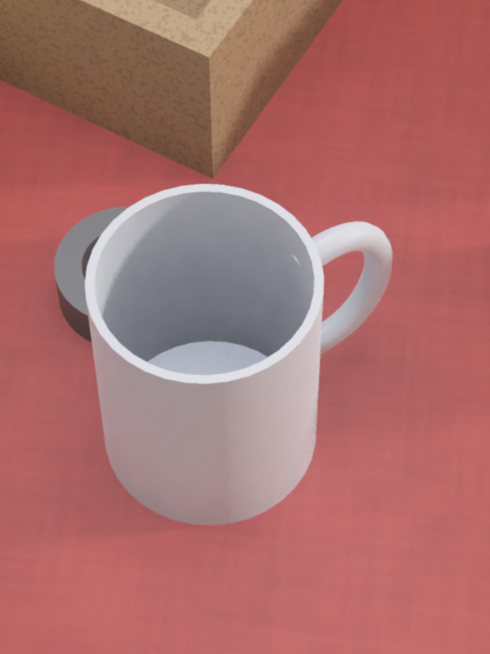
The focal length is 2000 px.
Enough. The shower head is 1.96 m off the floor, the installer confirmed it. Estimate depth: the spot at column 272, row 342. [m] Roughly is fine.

0.73 m.

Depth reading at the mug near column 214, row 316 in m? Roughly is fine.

0.73 m.

